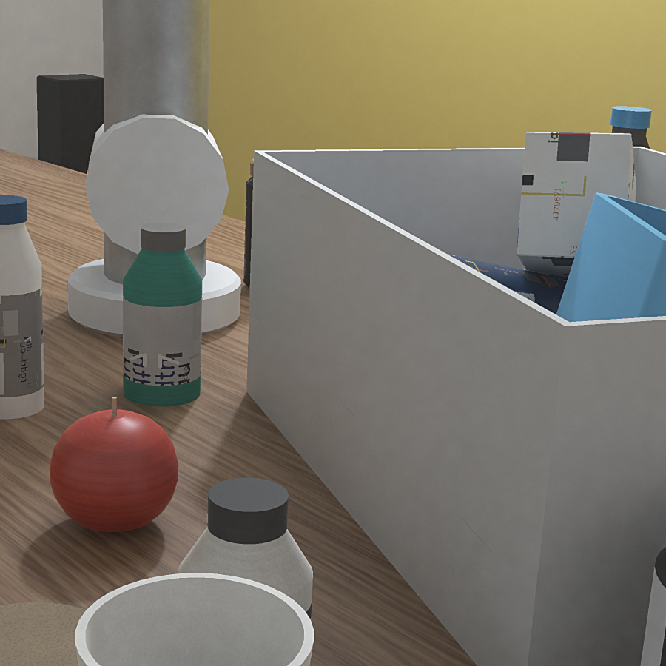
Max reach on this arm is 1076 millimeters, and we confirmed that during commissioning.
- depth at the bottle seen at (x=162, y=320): 816 millimeters.
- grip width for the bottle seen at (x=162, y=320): 52 millimeters.
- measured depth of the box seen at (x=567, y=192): 726 millimeters.
